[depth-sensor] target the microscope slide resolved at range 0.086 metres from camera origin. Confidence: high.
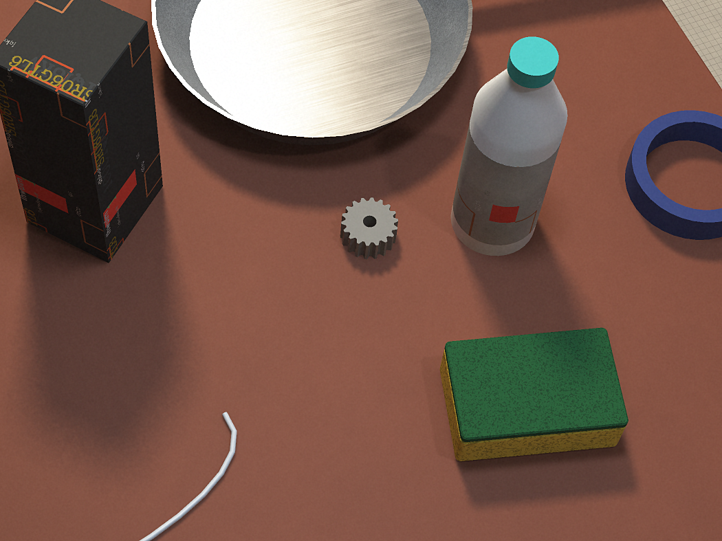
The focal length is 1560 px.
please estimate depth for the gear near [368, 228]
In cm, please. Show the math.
Physical span ≈ 4.0 cm
Opposite edges: (341, 225), (397, 231)
Span in pixels = √((397 - 341)² + (231 - 225)²) = 56 px
Distance from the camera = focal length · physical span / span in pixels = 1560 · 4.0 / 56 = 111.4 cm
